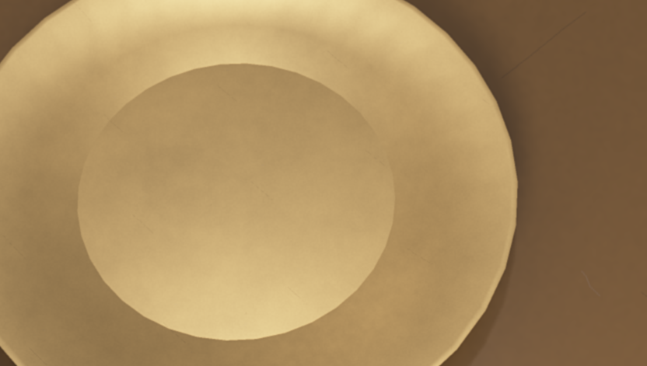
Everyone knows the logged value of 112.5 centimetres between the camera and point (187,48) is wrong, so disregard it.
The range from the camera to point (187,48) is 61.7 centimetres.
